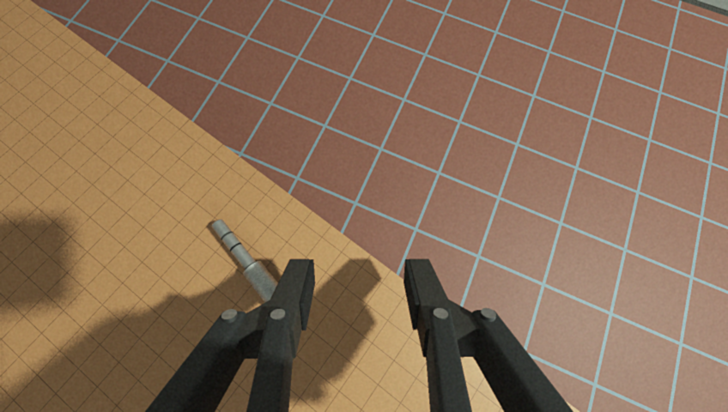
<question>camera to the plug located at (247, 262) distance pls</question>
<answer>Seen from the camera, the plug located at (247, 262) lies at a depth of 158 millimeters.</answer>
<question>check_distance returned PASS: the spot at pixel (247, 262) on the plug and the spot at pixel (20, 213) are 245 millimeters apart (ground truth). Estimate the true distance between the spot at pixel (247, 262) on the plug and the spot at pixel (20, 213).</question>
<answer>Between the spot at pixel (247, 262) on the plug and the spot at pixel (20, 213), the distance is 245 millimeters.</answer>
